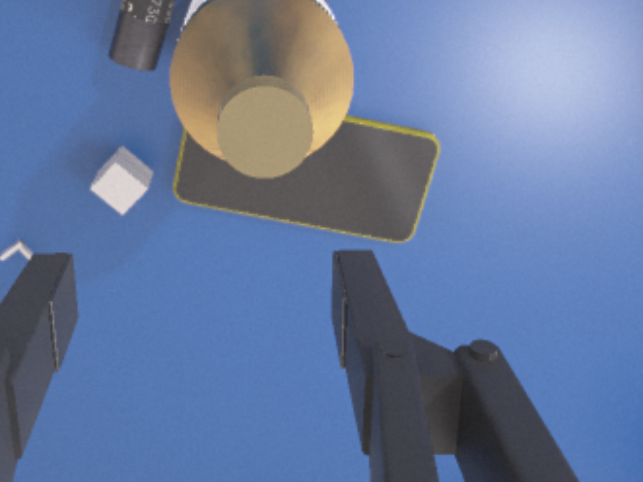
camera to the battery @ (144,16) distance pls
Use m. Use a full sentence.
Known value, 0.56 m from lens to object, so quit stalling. The range from the camera to the battery @ (144,16) is 0.56 m.
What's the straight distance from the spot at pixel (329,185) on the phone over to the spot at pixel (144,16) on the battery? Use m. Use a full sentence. The distance from the spot at pixel (329,185) on the phone to the spot at pixel (144,16) on the battery is 0.193 m.
